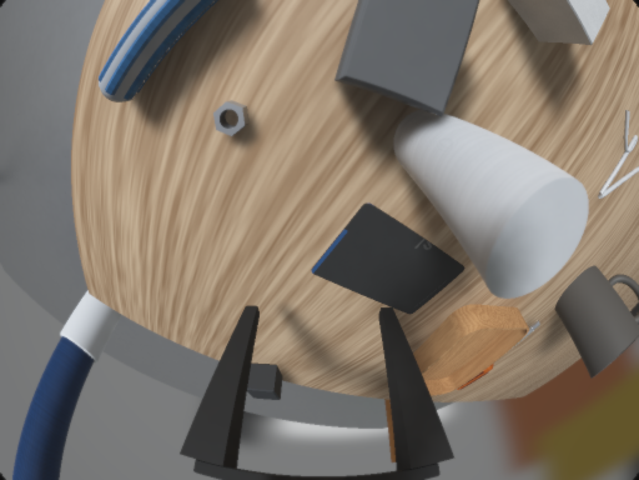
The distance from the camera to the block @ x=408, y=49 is 2 inches.
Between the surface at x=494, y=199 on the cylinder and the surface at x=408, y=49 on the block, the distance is 1.9 inches.
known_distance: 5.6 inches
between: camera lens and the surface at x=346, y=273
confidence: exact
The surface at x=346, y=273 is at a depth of 5.6 inches.
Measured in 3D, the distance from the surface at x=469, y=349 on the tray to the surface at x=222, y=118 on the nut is 11.2 inches.
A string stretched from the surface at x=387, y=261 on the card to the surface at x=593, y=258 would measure 9.7 inches.
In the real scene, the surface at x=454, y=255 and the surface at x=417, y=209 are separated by 1.8 inches, point to point.
